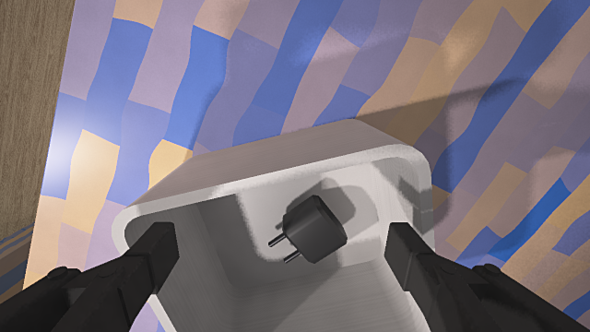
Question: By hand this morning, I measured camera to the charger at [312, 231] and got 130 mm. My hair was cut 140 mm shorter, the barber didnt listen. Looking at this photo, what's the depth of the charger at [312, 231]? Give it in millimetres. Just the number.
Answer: 130

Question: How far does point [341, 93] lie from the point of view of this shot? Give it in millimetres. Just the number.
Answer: 129

